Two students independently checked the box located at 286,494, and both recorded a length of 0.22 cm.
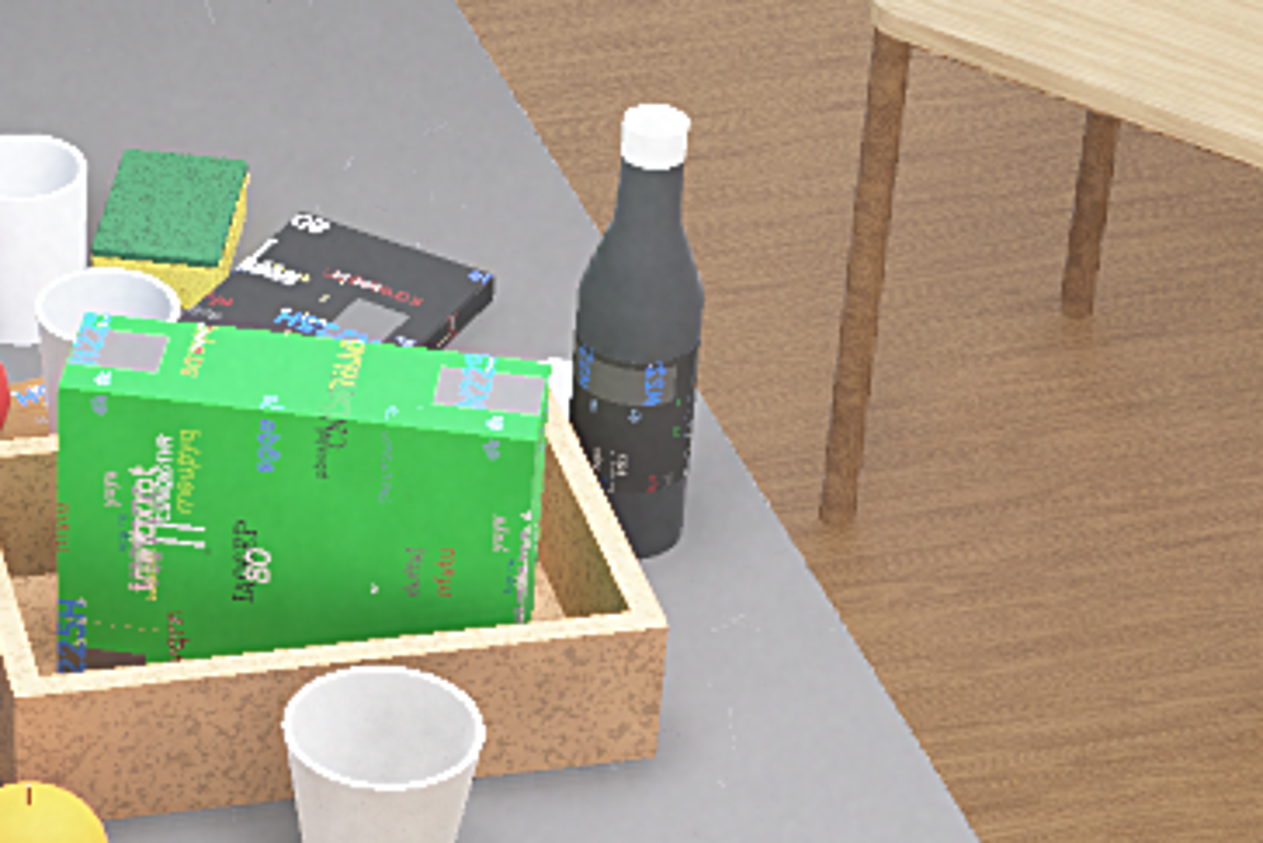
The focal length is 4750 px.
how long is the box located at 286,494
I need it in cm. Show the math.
0.22 cm can't be right, so I'll go by the picture.
Depth ~ 215.2 cm
Opposite edges: (62, 492), (541, 500)
Size in pixels = sqrt((541 - 62)**2 + (500 - 492)**2) = 479 px
Actual size = depth * size in pixels / focal length = 215.2 * 479 / 4750 = 21.7 cm
